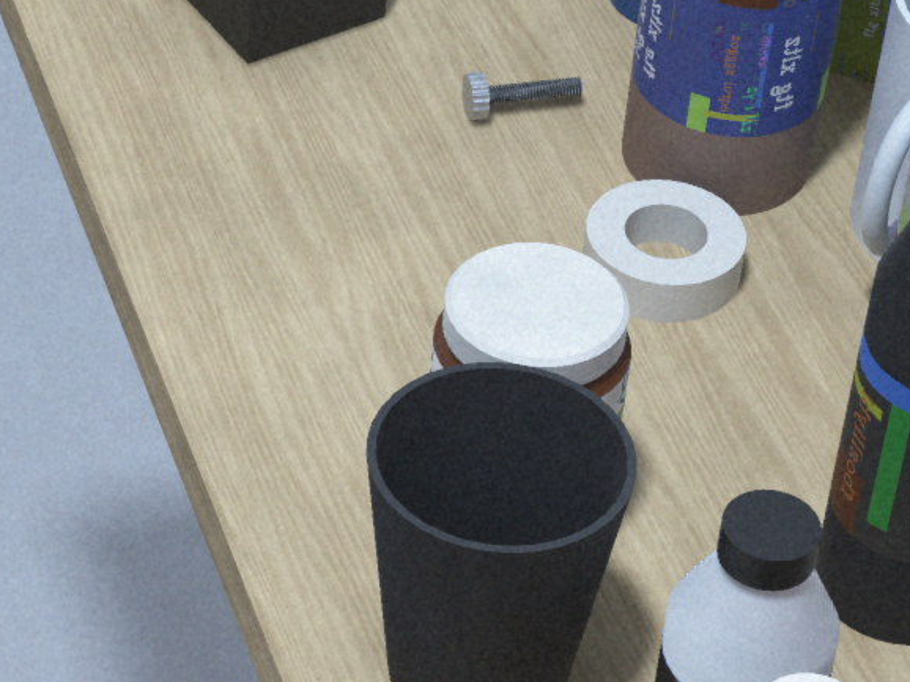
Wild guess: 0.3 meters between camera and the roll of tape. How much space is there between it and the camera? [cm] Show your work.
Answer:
Actual span ≈ 6.0 cm
Endpoints: (585, 240), (743, 261)
Span in the image = sqrt((743 - 585)^2 + (261 - 240)^2) = 159 px
Focal length ≈ 3420 px
Depth = focal length * actual span / span in the image = 3420 * 6.0 / 159 = 129.1 cm
